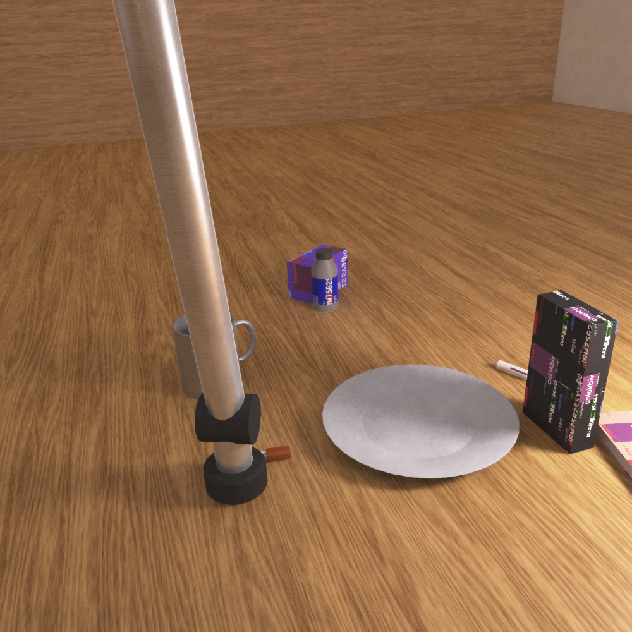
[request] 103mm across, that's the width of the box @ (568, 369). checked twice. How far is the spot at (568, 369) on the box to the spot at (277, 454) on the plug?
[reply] About 370mm
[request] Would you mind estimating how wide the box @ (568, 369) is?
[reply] 103mm
